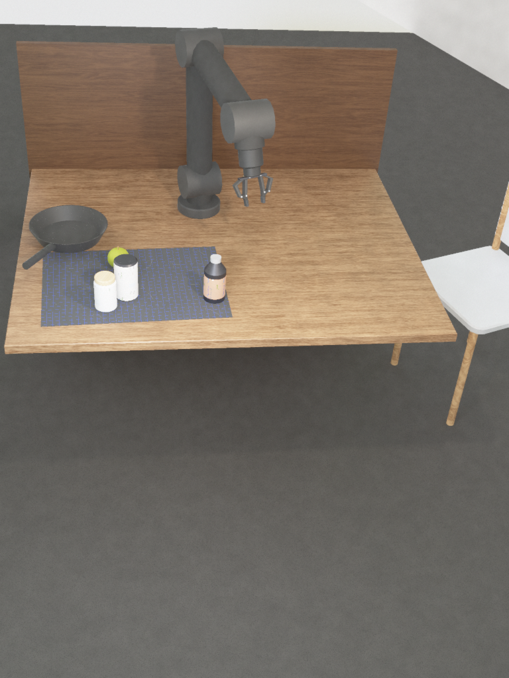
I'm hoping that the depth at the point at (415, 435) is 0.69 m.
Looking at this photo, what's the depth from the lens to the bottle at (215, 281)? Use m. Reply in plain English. The z-distance from the camera to the bottle at (215, 281) is 2.49 m.
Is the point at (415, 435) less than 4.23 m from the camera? yep
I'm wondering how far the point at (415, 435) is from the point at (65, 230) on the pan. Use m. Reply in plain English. Straight-line distance, the point at (65, 230) on the pan to the point at (415, 435): 1.44 m.
